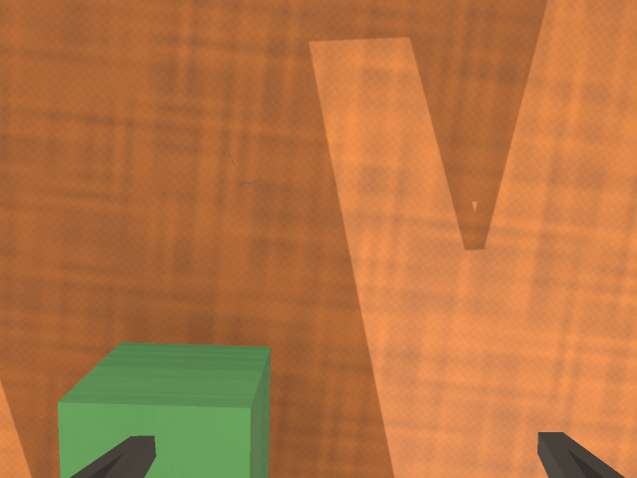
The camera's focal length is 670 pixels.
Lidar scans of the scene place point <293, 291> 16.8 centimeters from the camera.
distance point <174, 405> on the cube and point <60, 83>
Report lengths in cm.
8.2
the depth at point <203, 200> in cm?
16.5
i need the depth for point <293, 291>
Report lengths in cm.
16.8
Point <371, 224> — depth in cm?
16.5
